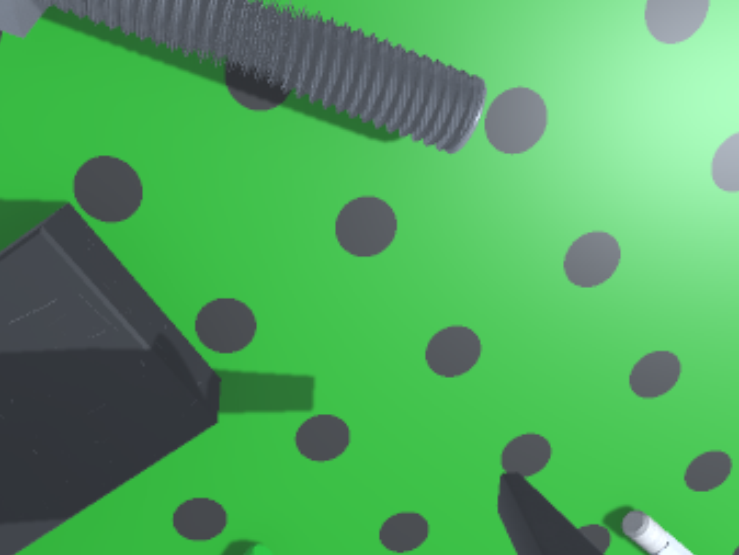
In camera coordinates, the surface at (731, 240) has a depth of 6.4 in.
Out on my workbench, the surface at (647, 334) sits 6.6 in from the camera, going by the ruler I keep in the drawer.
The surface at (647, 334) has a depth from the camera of 6.6 in.
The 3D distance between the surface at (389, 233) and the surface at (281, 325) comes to 1.3 in.
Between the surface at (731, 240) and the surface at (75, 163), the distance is 6.1 in.
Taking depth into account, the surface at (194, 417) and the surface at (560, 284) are 3.6 in apart.
